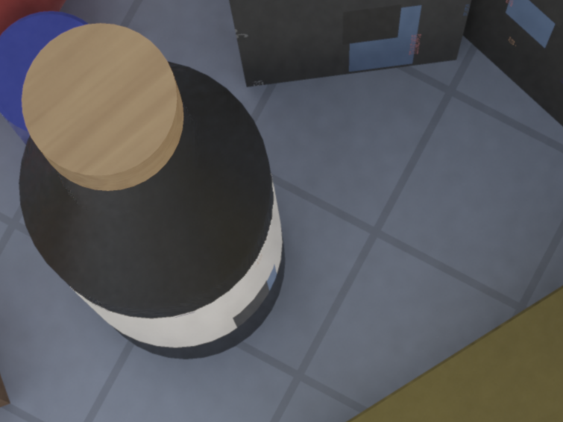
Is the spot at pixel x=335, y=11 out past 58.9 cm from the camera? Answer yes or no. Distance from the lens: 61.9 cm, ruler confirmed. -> Yes.
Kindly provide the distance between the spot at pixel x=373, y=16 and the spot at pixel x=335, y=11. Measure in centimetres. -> Approx. 1.7 cm.
